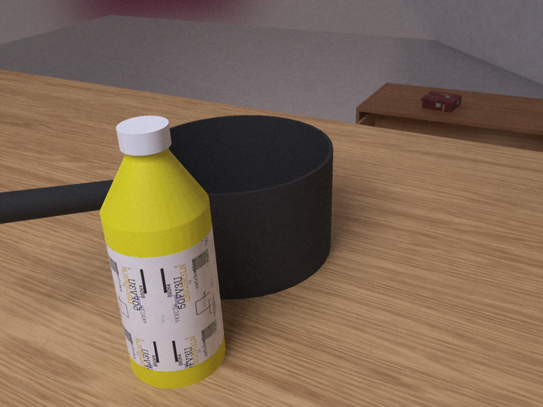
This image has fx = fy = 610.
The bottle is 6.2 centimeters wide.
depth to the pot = 43.6 centimeters
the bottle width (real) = 6.2 centimeters
